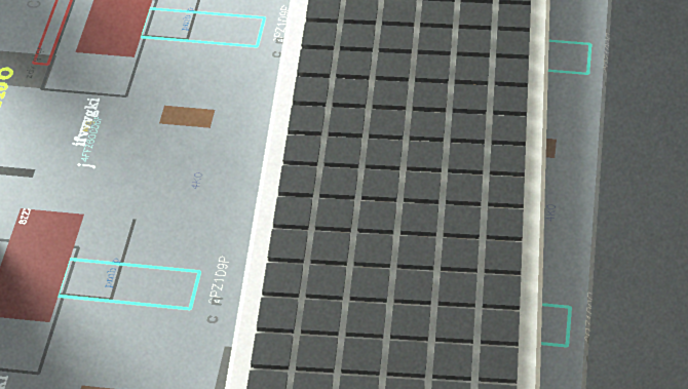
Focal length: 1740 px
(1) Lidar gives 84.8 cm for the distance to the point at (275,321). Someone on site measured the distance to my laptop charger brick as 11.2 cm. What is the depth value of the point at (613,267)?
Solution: around 196.8 cm
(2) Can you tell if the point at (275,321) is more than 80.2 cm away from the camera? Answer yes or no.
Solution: yes
